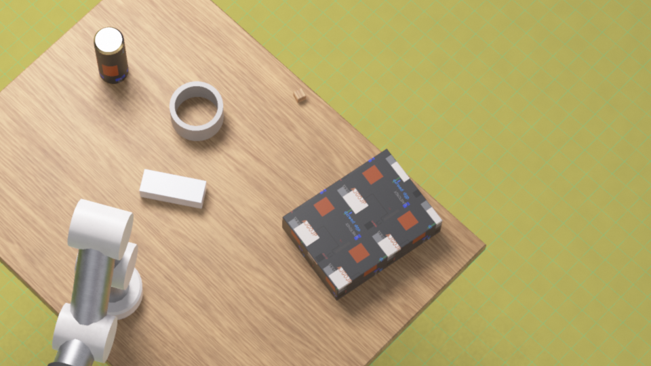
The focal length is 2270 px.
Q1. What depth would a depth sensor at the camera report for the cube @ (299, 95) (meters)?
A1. 3.99

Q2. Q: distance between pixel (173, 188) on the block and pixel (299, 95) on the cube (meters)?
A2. 0.28

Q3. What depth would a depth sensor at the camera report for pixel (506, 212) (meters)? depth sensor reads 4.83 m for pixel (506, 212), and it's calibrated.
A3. 4.83

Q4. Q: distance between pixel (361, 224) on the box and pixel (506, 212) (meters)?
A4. 1.02

